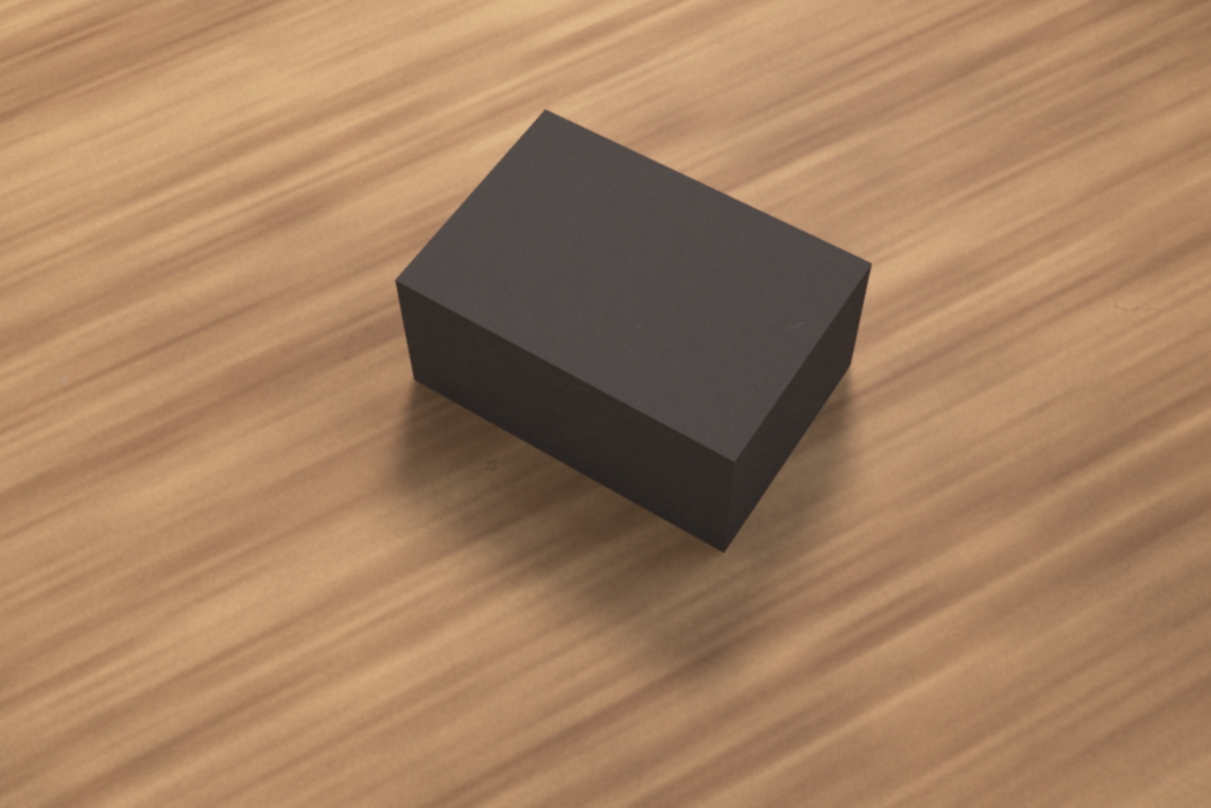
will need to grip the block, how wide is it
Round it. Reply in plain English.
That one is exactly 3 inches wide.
The physical width of the block comes out to 3 inches.
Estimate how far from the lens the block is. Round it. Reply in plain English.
The block sits 11 inches from the camera.
